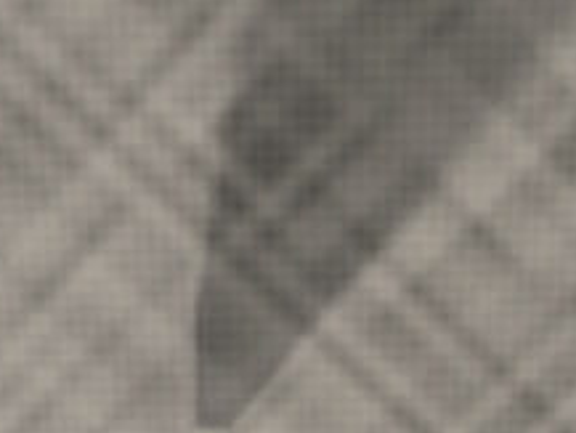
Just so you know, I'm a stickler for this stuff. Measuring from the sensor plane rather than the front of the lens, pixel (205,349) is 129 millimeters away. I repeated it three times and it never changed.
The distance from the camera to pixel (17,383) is 129 millimeters.
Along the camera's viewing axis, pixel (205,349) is 129 millimeters out.
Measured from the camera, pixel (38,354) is 128 millimeters away.
